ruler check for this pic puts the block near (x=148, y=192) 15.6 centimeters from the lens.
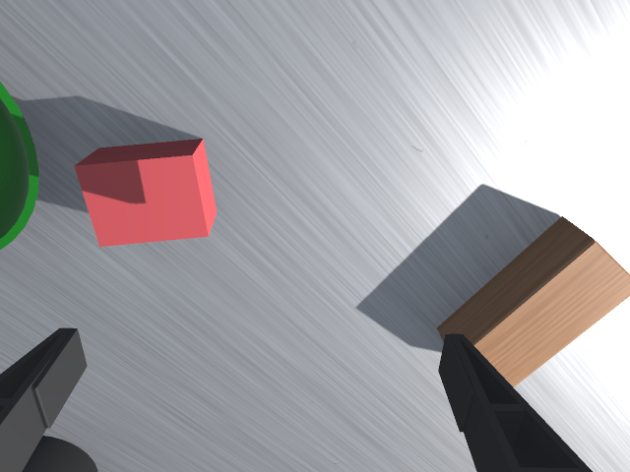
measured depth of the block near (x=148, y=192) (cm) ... 15.6
